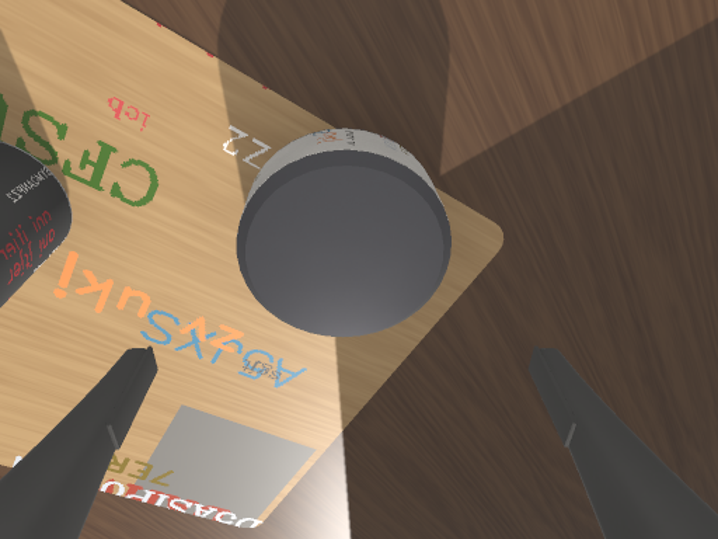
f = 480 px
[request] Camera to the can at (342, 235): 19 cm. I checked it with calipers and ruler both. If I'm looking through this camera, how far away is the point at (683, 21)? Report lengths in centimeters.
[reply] About 18.9 cm.
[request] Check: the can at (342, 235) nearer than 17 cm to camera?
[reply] No.
